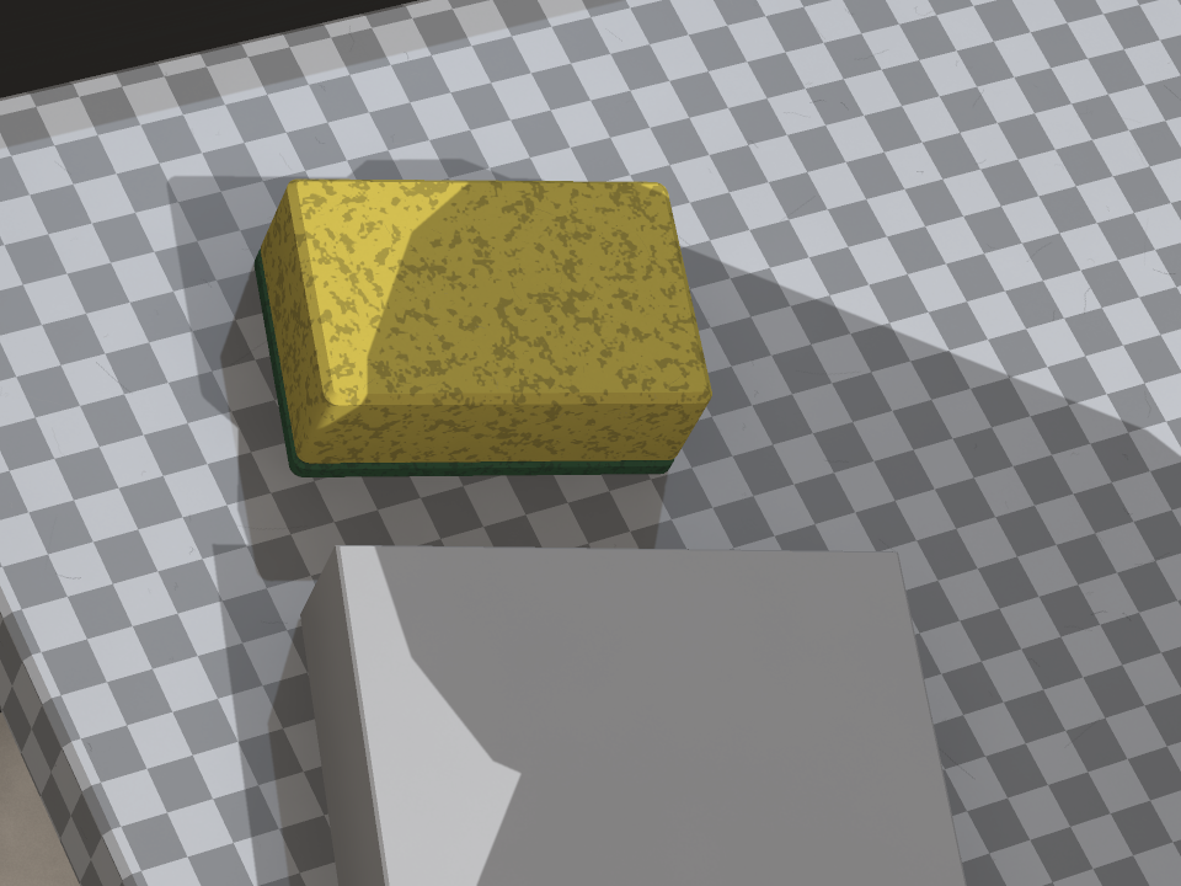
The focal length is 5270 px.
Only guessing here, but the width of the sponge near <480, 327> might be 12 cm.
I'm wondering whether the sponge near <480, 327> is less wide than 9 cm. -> Yes.
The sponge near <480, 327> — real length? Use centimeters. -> 11 cm.
